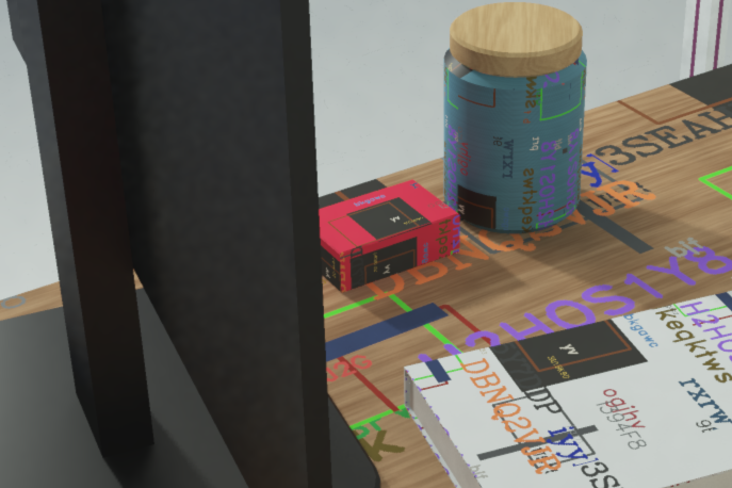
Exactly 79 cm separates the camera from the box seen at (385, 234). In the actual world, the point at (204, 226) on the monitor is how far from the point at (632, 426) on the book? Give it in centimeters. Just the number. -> 24
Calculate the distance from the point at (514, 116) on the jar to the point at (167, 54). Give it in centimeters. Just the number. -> 33
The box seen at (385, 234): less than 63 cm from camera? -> no
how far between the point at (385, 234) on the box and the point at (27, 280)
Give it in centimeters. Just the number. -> 151
